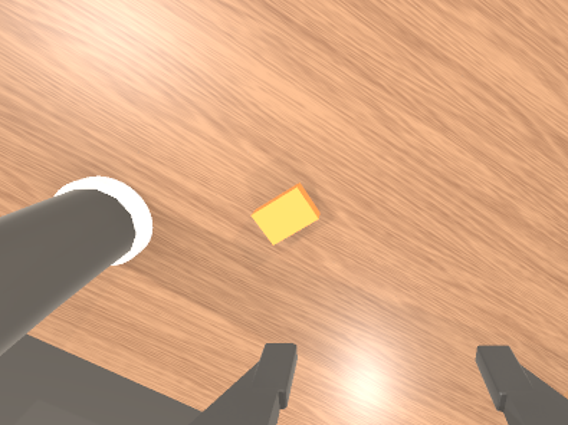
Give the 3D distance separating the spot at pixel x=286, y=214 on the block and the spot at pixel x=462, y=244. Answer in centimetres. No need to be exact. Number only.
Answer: 18
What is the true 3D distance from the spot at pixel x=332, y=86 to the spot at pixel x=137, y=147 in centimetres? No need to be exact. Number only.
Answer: 20
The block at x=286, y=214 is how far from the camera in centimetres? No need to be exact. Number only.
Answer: 35
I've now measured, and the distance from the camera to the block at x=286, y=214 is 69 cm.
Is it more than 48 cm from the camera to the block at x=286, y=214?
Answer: Yes
